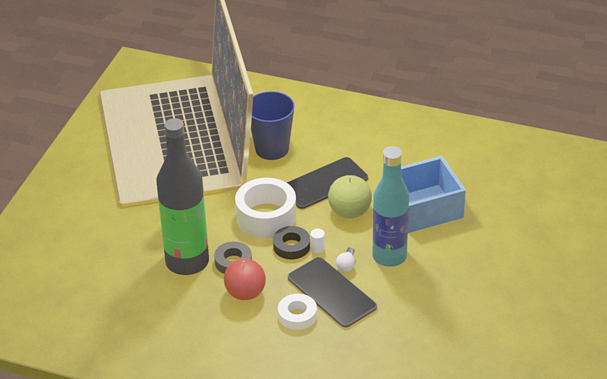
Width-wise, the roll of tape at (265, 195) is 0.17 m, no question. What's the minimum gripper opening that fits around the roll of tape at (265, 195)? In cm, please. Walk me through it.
Real span = 17.0 cm (from the question)
No estimate is needed, so the answer is 17.0 cm.
